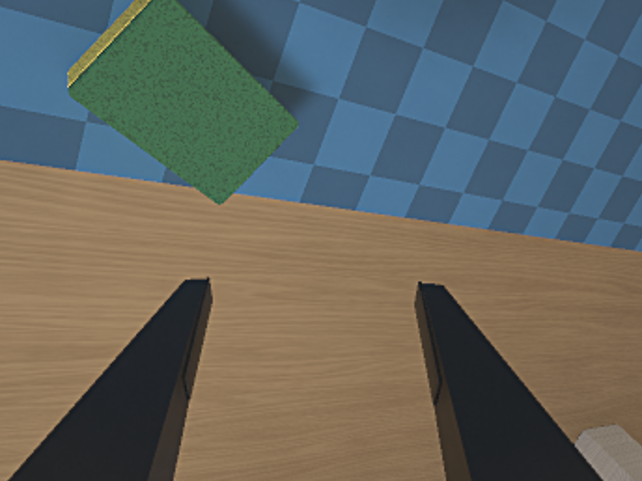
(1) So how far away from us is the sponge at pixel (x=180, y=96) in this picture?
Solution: That's 267 mm.
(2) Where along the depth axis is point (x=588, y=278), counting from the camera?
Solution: That's 2026 mm.
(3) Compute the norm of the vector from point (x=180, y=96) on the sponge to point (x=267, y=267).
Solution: Roughly 1065 mm.
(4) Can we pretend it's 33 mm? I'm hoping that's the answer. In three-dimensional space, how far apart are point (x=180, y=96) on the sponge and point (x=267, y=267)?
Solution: approx 1065 mm
